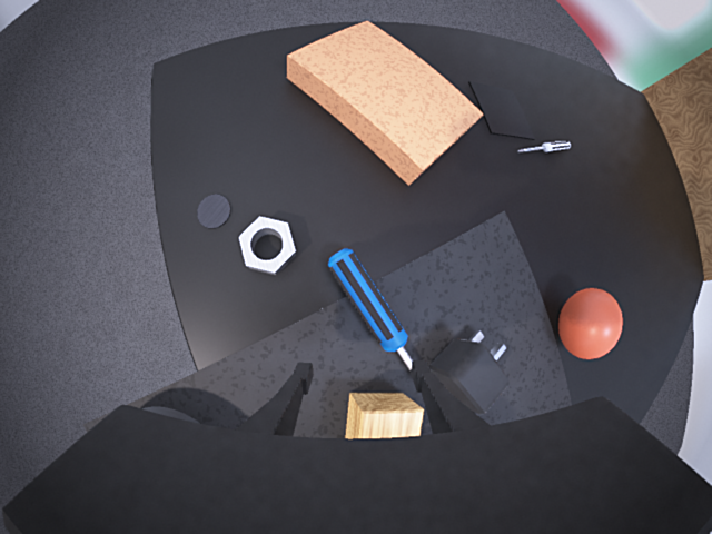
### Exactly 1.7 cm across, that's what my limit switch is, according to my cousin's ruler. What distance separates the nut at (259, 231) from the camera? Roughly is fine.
Depth: 18 cm.

